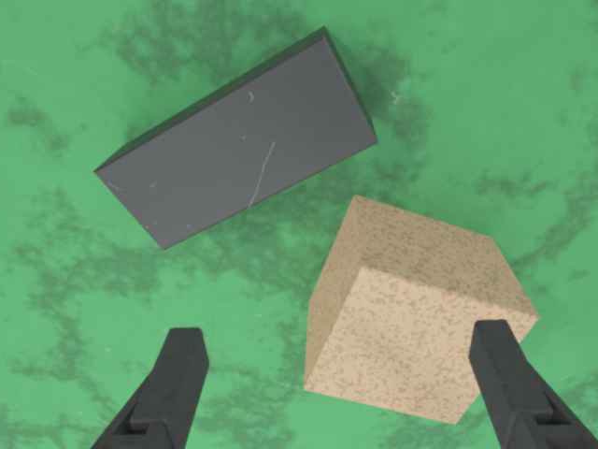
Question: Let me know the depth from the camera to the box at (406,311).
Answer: About 17 cm.

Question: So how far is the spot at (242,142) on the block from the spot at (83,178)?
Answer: About 9.5 cm.

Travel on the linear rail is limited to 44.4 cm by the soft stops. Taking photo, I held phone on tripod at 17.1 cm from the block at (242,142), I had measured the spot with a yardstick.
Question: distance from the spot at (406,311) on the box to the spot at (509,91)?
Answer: About 10.6 cm.

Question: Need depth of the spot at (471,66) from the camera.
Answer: About 18 cm.

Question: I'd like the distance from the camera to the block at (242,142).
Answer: 17.1 cm.

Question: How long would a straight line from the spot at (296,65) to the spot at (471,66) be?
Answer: About 7.8 cm.

